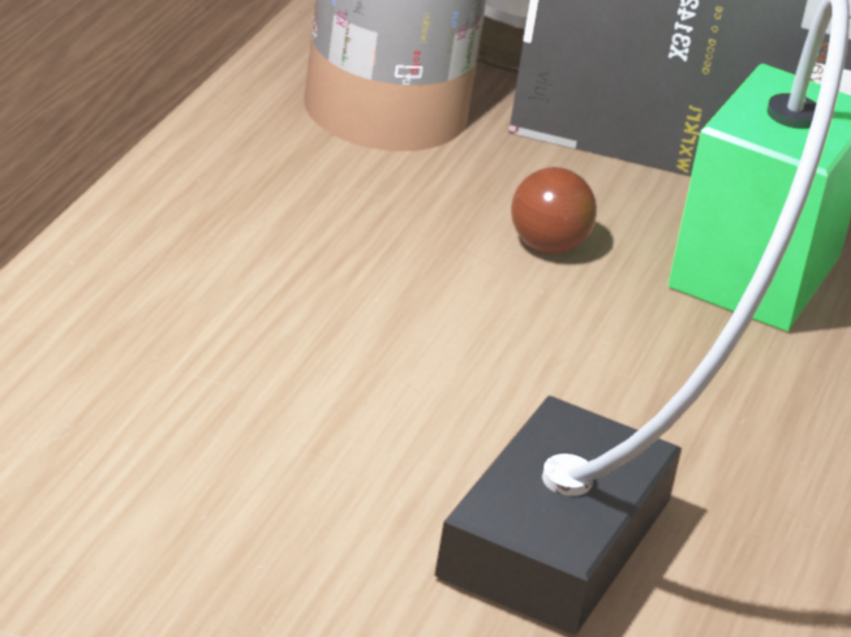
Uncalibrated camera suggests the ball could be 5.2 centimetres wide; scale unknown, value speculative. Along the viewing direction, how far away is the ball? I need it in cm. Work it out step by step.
Physical size ≈ 4.2 cm
Edge pixels: (511, 210), (596, 210)
Apparent size = 596 - 511 = 85 px
Focal length ≈ 2430 px
Depth = focal length × physical size / apparent size = 2430 × 4.2 / 85 = 120.1 cm
